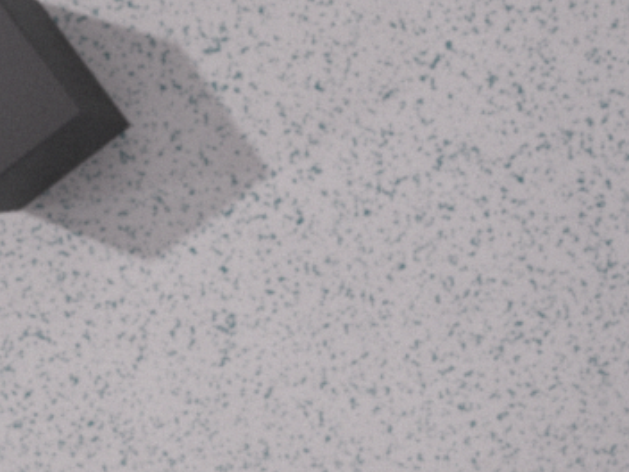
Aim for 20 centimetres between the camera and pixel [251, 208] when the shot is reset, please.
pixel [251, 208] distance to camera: 25.8 centimetres
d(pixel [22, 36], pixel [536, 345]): 20 centimetres
